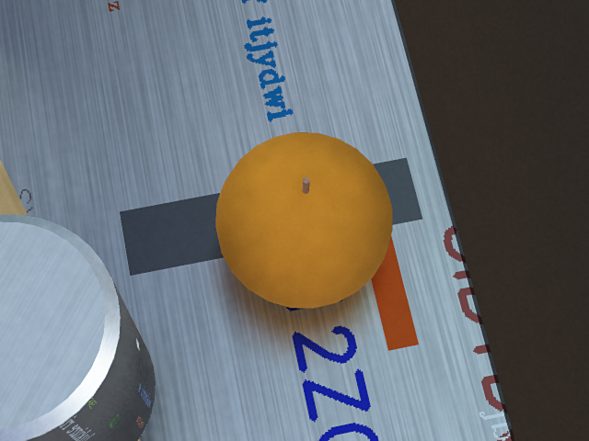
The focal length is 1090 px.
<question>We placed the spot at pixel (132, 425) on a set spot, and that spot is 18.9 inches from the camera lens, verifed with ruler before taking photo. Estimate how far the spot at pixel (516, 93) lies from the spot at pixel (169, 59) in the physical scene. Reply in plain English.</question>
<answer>Straight line: 18.4 inches.</answer>
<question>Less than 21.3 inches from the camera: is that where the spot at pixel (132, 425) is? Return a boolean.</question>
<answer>True</answer>
